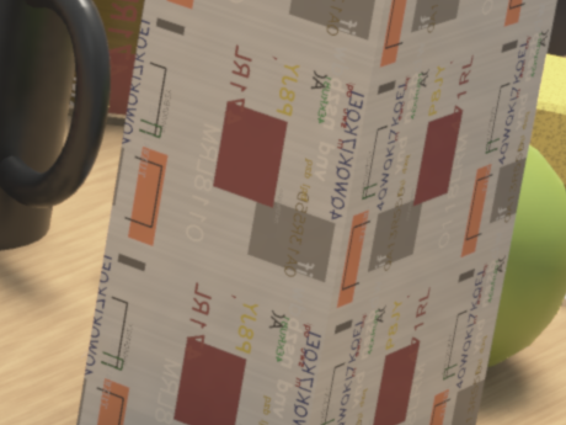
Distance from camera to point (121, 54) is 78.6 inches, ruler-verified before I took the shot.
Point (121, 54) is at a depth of 78.6 inches.
